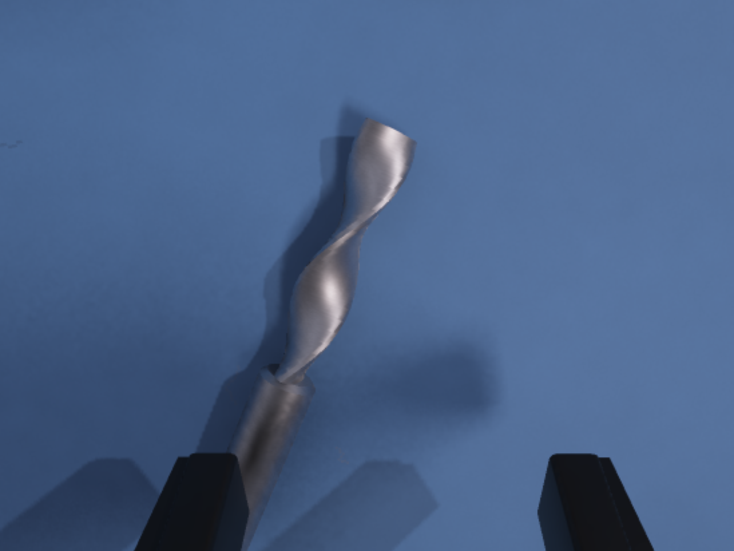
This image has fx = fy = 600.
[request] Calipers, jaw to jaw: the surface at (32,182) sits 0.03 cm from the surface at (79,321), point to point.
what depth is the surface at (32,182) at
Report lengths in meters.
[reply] It's about 0.125 meters away.
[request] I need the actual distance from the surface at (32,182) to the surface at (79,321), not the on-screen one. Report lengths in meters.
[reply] That 0.03 cm doesn't fit this picture. I'd estimate 0.03 meters.
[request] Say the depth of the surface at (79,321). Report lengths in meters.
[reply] The camera is 0.13 meters from the surface at (79,321).
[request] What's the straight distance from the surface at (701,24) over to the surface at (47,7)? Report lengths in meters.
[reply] Roughly 0.132 meters in a straight line.
